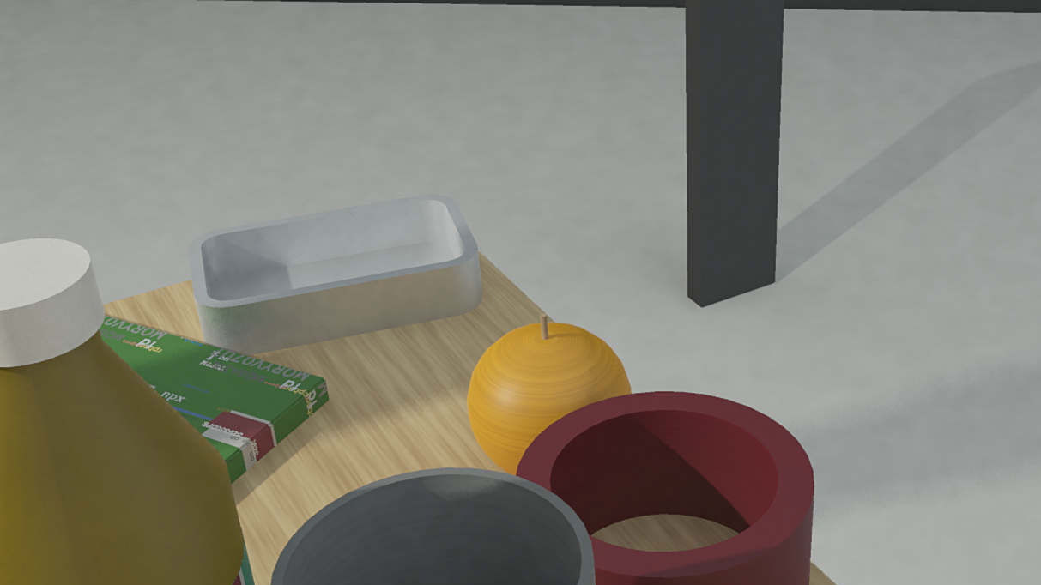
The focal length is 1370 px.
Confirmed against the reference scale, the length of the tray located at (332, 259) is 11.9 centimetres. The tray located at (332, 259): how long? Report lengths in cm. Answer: 11.9 centimetres
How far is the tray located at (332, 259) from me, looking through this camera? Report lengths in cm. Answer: roughly 63.5 centimetres
